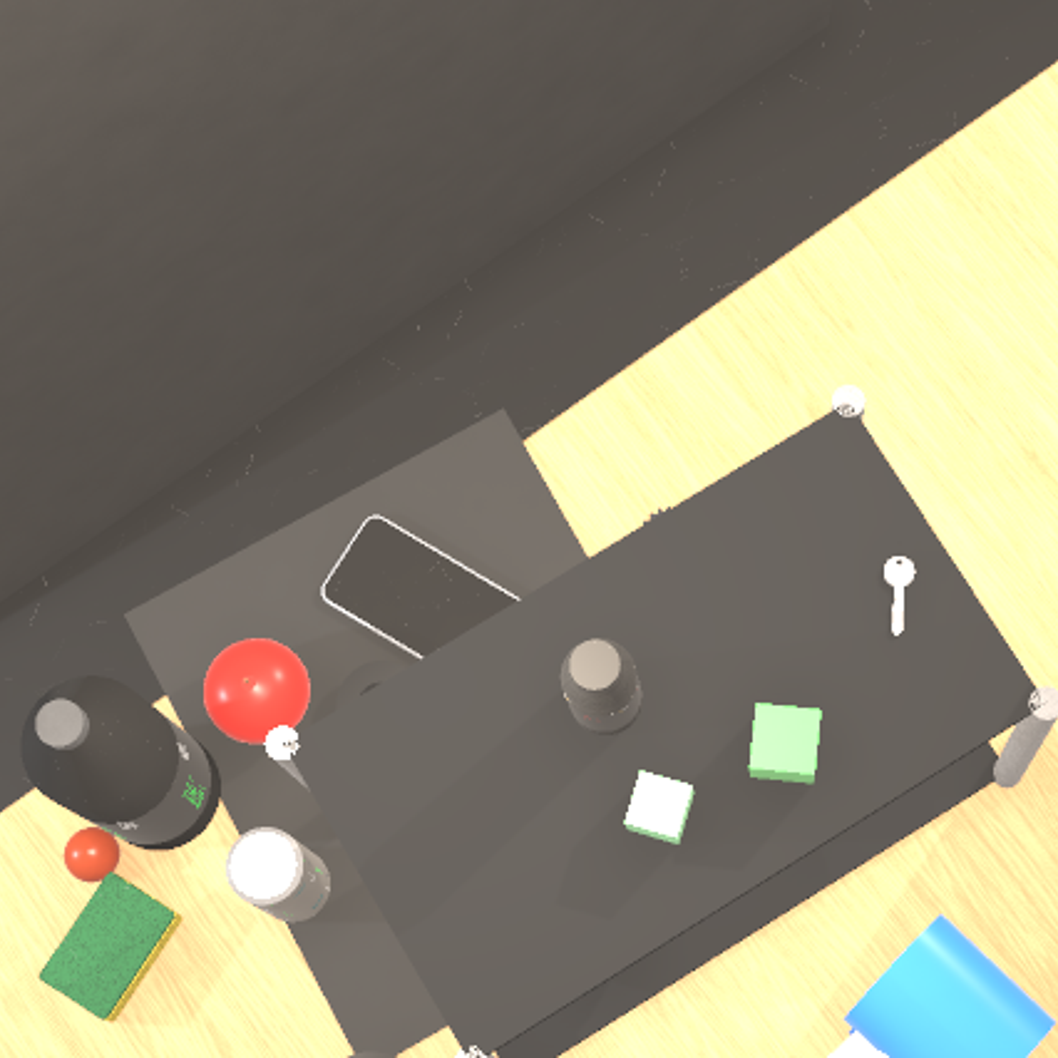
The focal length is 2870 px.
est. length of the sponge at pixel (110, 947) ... 0.09 meters
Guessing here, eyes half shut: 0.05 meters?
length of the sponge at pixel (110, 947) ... 0.09 meters
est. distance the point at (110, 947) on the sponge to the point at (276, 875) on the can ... 0.17 meters
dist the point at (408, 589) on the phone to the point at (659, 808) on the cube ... 0.44 meters
